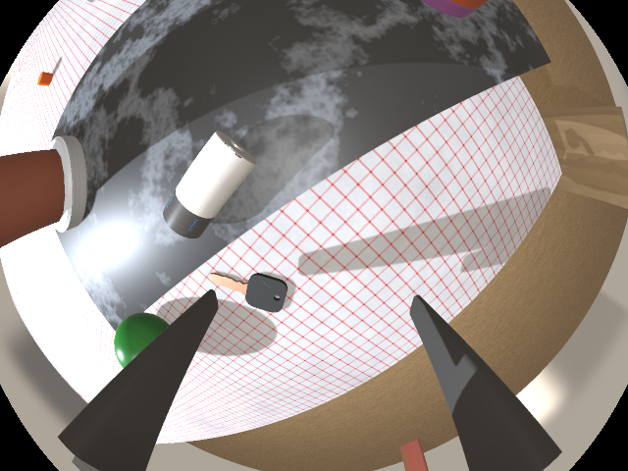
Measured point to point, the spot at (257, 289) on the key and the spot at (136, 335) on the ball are 4 inches apart.
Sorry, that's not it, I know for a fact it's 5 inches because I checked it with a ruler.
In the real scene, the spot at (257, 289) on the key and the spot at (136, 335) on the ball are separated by 5 inches, point to point.
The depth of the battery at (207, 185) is 5 inches.
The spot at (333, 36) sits 4 inches from the camera.
